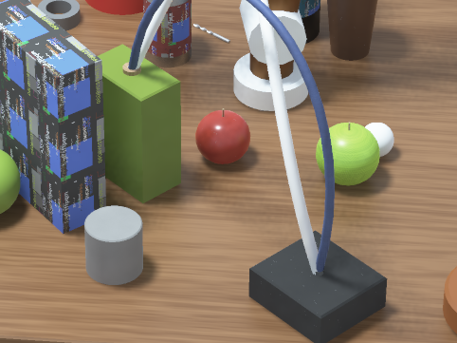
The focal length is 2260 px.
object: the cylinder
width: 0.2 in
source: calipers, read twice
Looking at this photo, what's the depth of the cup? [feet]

8.9 ft

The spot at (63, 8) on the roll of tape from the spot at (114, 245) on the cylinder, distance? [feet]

1.8 ft

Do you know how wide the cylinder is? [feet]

That 0.2 in doesn't fit this picture. I'd estimate 0.2 ft.

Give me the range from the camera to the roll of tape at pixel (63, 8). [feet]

9.3 ft

